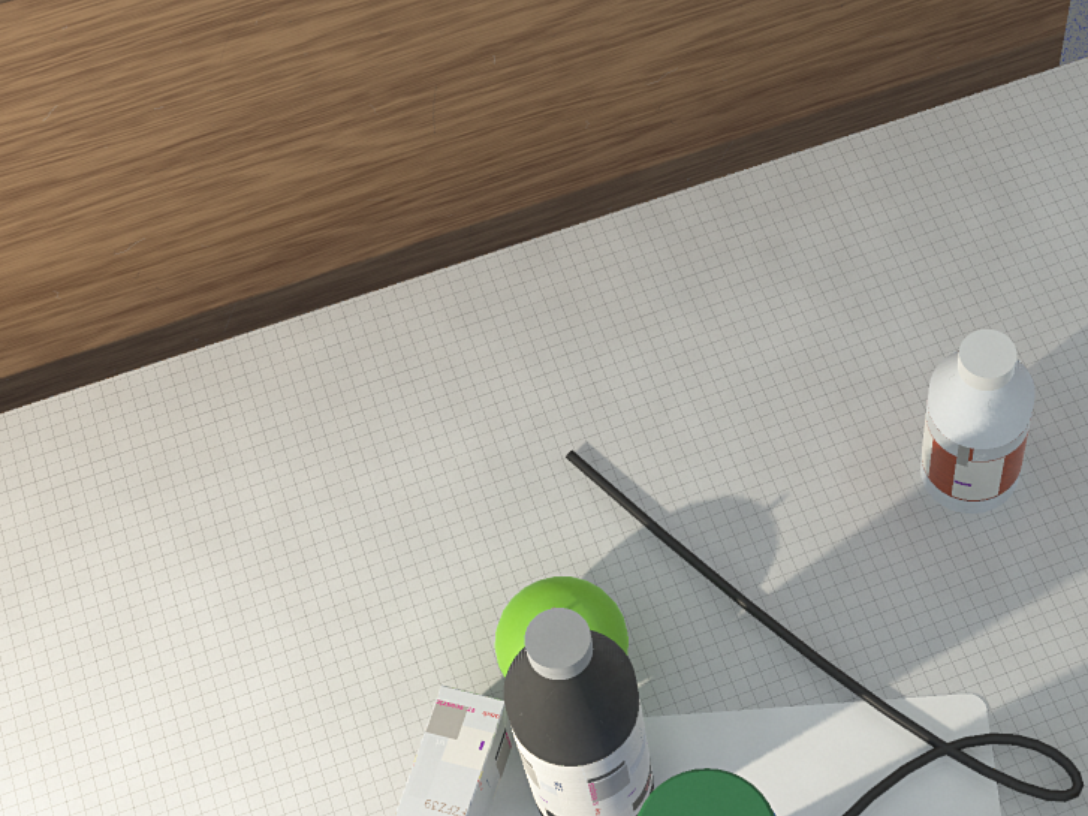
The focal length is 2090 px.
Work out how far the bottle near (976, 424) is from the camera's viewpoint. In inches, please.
43.6 inches.

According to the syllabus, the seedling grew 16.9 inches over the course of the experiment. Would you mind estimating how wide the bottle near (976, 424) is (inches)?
2.1 inches.

